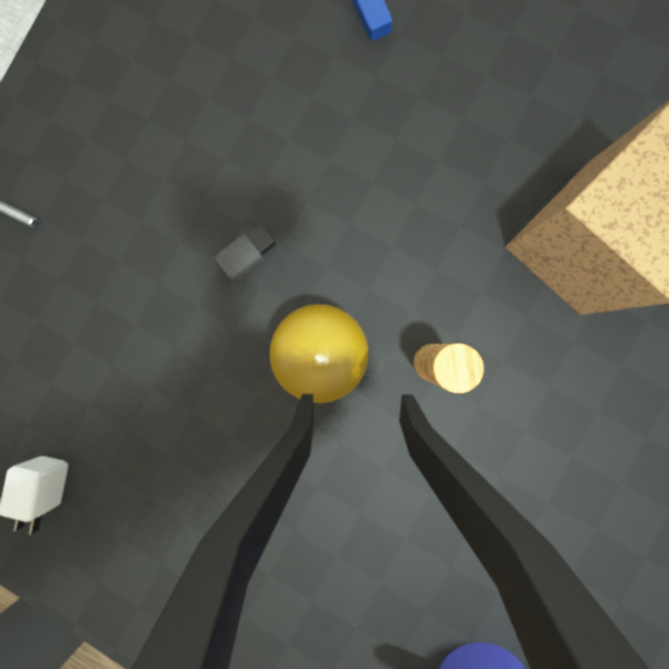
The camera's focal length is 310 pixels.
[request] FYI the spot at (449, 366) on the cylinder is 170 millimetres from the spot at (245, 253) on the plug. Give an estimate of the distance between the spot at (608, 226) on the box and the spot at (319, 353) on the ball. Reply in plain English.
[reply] From the spot at (608, 226) on the box to the spot at (319, 353) on the ball it is 176 millimetres.
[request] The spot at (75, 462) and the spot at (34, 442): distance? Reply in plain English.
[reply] Straight-line distance, the spot at (75, 462) to the spot at (34, 442): 41 millimetres.
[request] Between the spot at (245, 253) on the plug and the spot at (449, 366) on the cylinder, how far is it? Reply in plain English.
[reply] The distance from the spot at (449, 366) on the cylinder to the spot at (245, 253) on the plug is 170 millimetres.
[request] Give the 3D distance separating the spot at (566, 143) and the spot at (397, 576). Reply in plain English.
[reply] From the spot at (566, 143) to the spot at (397, 576) it is 364 millimetres.
